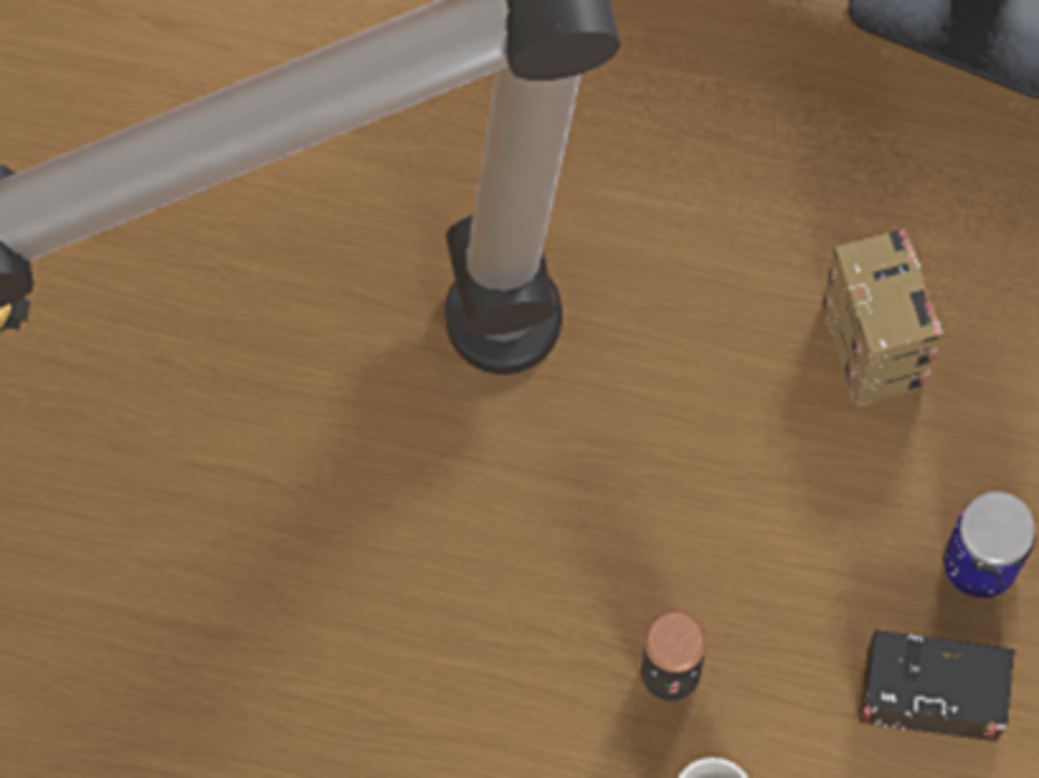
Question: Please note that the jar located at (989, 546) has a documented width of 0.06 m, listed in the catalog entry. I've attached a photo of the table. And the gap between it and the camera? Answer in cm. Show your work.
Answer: Actual size: about 6.0 cm (given)
Opposite edges: (955, 527), (1023, 561)
Size in the image = sqrt((1023 - 955)^2 + (561 - 527)^2) = 76 px
Focal length: about 3150 px
Distance = focal length * actual size / size in the image = 3150 * 6.0 / 76 = 248.7 cm
